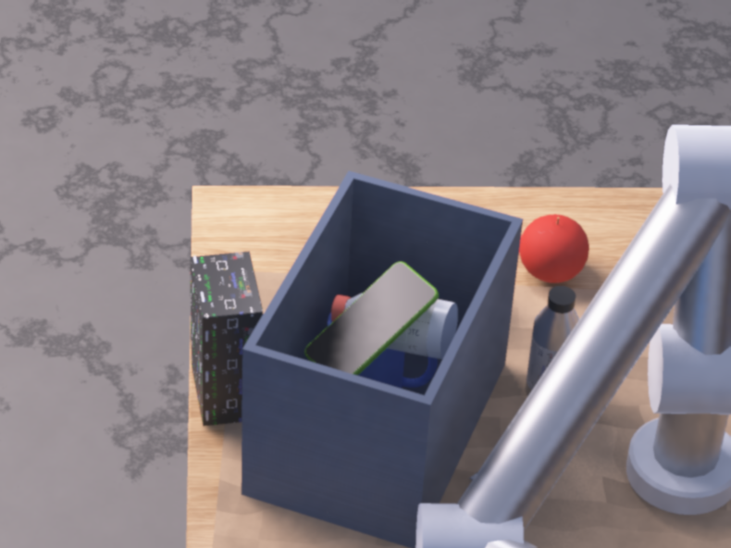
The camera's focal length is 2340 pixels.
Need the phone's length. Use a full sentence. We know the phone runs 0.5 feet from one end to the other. The overall length of the phone works out to 0.5 feet.
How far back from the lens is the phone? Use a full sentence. Along the camera's viewing axis, the phone is 8.9 feet out.
